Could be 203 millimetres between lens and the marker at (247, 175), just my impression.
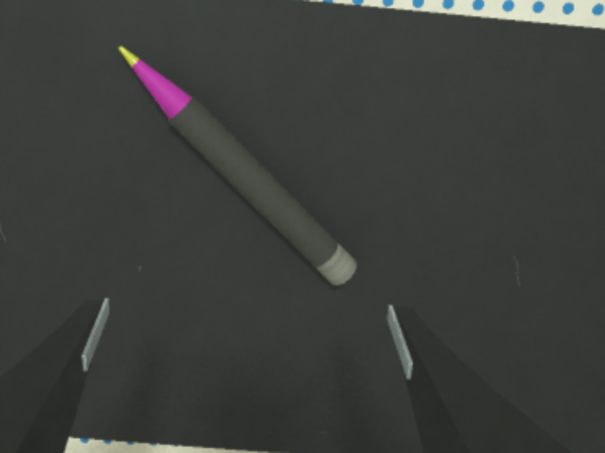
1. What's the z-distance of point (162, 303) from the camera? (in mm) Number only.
283
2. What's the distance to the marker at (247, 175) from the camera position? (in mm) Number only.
245
